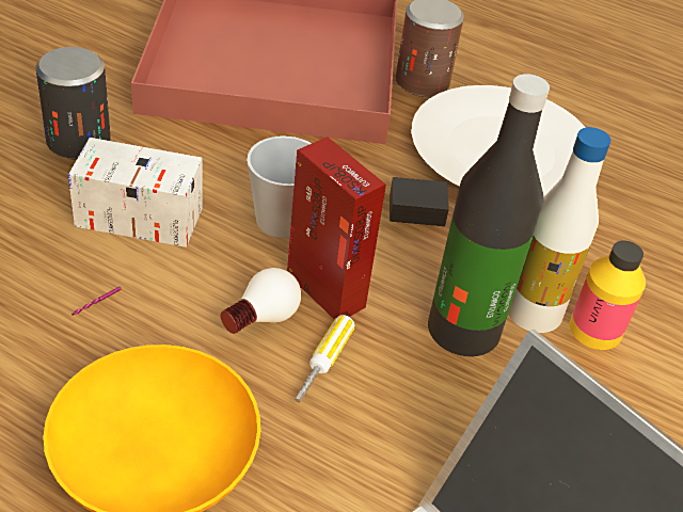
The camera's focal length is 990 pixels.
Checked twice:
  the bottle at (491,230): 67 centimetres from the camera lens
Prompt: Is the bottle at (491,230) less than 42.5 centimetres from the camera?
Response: no

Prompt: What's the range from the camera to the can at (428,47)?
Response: 95.9 centimetres

